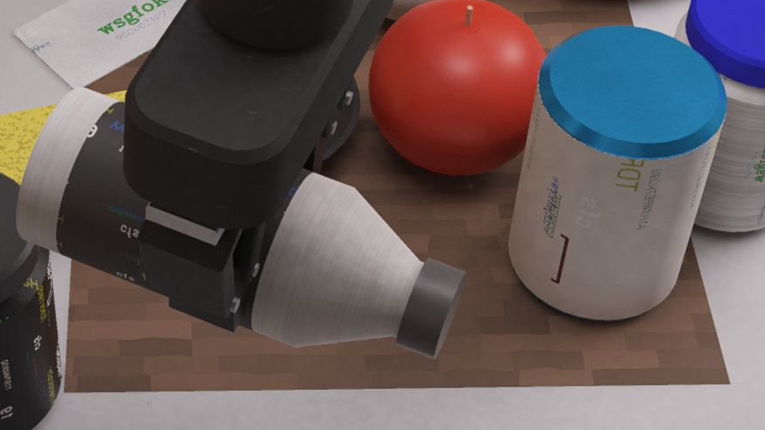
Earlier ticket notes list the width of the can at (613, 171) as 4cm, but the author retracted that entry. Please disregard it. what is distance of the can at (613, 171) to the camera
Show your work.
Real size ≈ 7.2 cm
Edges: (525, 147), (700, 199)
Apparent size = √((700 - 525)² + (199 - 147)²) = 183 px
Focal length ≈ 1750 px
Depth = focal length × real size / apparent size = 1750 × 7.2 / 183 = 68.9 cm
